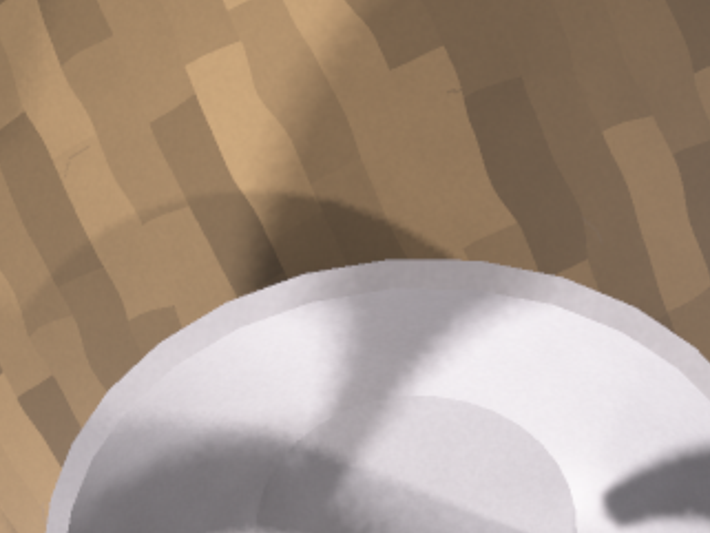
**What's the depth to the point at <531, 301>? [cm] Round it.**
7 cm

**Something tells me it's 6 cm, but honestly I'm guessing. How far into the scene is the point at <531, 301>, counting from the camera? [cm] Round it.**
7 cm

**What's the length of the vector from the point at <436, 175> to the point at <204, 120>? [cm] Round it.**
3 cm

